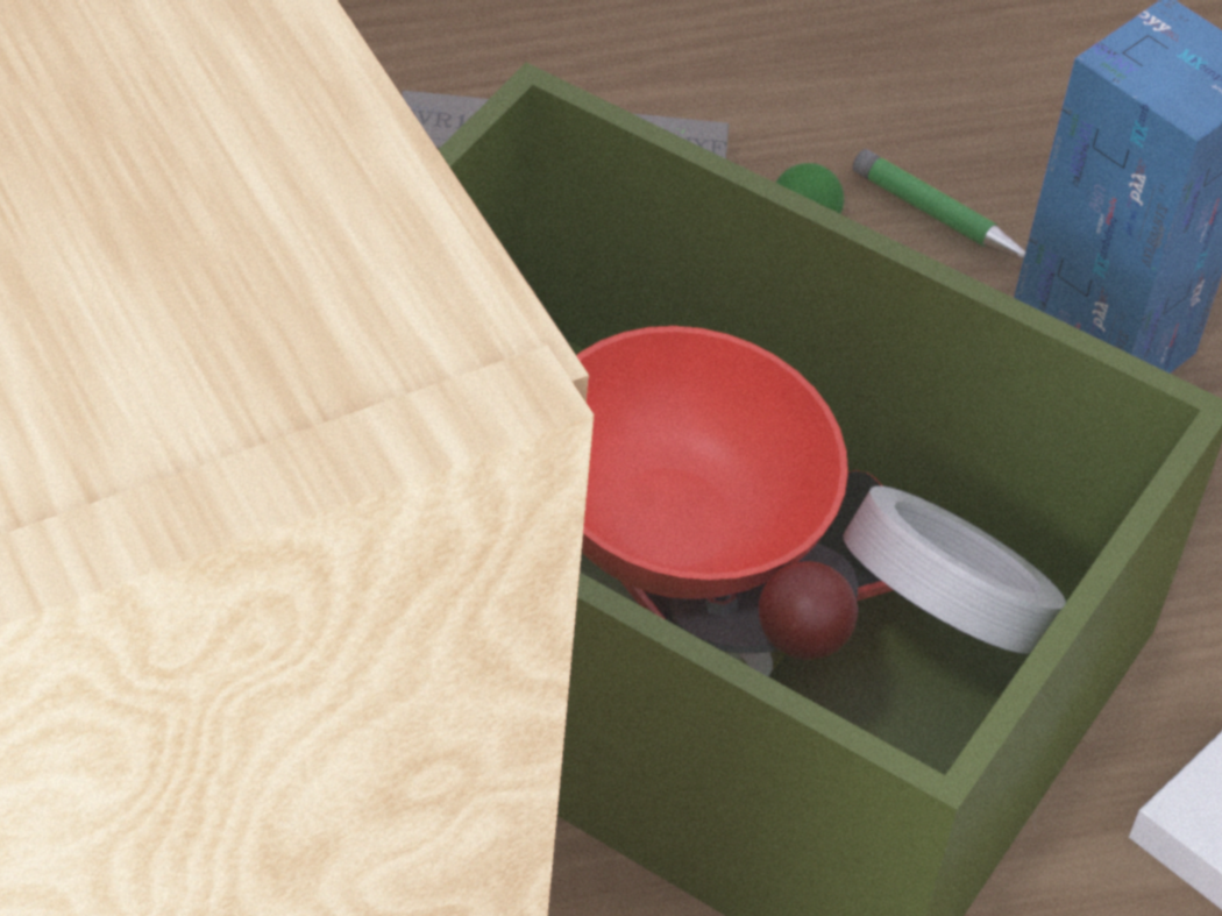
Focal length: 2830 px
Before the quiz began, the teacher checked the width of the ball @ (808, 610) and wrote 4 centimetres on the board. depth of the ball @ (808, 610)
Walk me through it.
Actual size = 4.0 cm (as stated)
Edges: (759, 610), (857, 610)
Size in pixels = 857 - 759 = 98 px
Depth = focal length * actual size / size in pixels = 2830 * 4.0 / 98 = 115.5 cm
